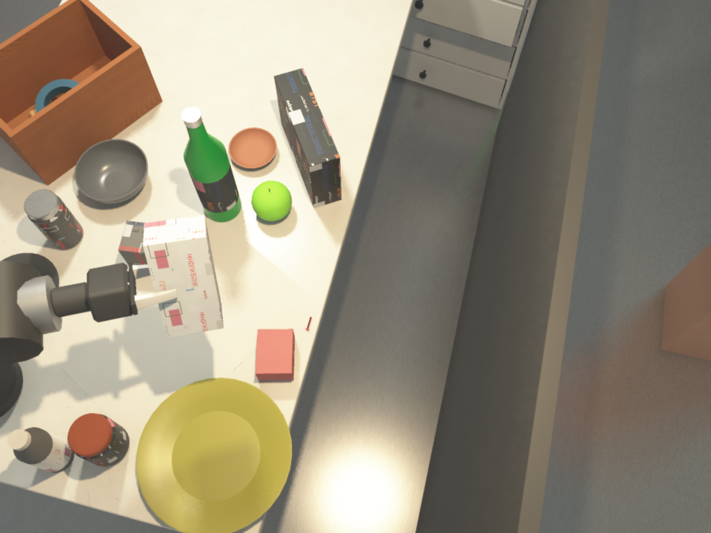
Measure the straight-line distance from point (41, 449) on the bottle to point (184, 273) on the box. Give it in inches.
15.2
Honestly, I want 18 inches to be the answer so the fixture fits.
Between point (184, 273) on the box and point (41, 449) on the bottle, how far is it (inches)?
15.2
